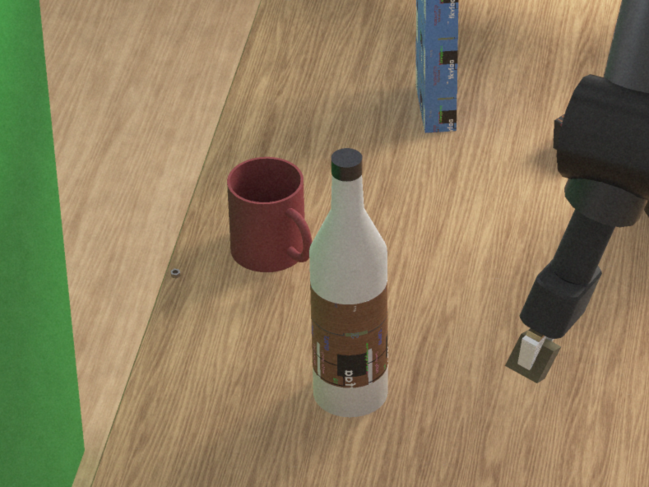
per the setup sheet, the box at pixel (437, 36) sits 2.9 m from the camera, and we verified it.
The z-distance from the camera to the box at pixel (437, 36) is 2.9 m.
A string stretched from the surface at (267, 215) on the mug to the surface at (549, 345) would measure 0.42 m.
